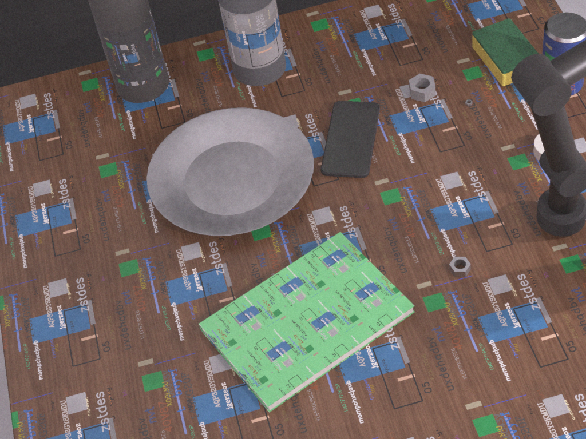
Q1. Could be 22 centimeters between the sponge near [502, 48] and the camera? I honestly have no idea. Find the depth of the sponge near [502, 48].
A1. 185 centimeters

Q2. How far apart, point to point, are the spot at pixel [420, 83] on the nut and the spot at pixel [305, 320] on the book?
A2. 48 centimeters

